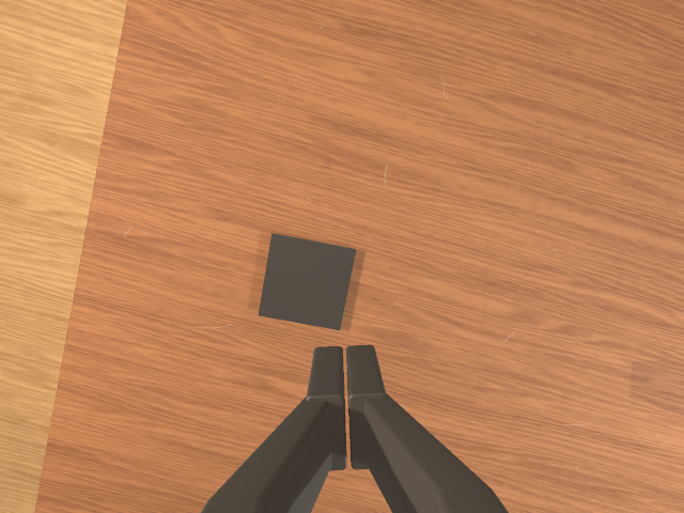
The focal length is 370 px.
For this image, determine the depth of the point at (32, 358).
1045 millimetres
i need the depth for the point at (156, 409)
309 millimetres
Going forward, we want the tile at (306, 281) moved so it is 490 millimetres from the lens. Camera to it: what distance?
286 millimetres
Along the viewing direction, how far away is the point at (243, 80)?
271 millimetres
